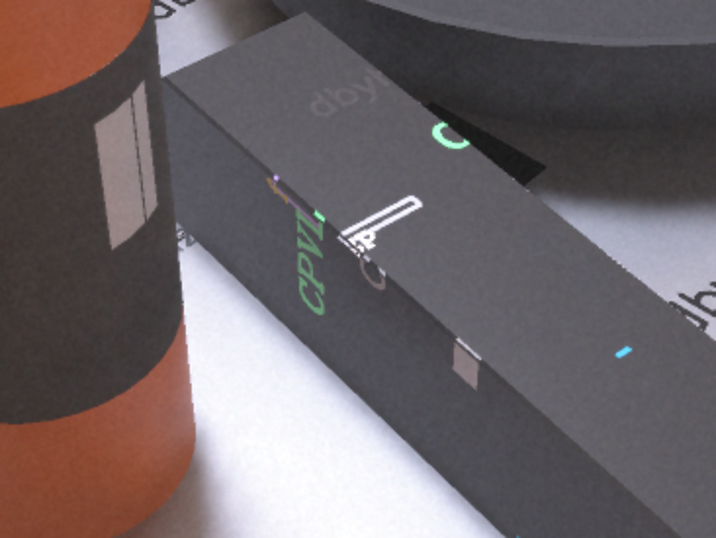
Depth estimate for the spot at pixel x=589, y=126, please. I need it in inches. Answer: 18.4 inches
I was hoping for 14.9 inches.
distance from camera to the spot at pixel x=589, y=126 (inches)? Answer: 18.4 inches
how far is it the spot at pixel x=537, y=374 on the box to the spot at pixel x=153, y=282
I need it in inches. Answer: 2.9 inches
